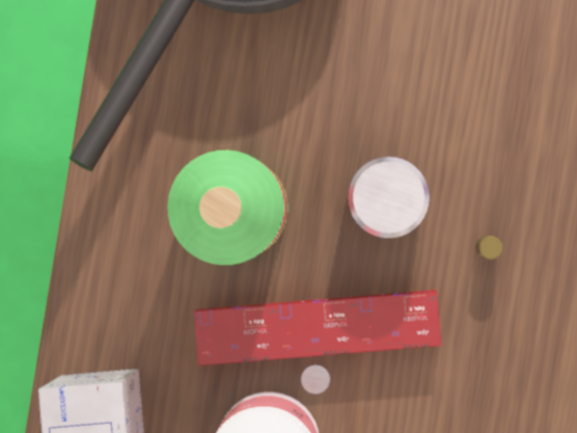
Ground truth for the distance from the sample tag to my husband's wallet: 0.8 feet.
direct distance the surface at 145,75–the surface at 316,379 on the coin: 1 foot.
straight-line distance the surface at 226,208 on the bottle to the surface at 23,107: 3.8 feet.
